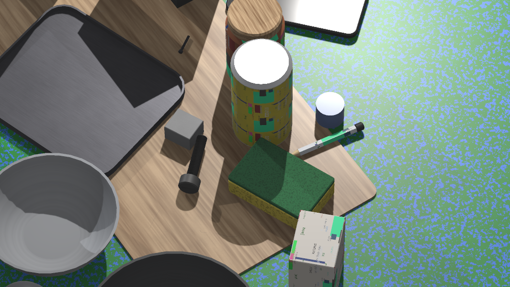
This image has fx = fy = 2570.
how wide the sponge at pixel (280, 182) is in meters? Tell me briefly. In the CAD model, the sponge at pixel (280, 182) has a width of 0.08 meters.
The width across the sponge at pixel (280, 182) works out to 0.08 meters.
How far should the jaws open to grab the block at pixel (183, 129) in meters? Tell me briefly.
The width across the block at pixel (183, 129) works out to 0.04 meters.
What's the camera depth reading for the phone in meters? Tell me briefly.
The distance between the lens and the phone is 3.38 meters.
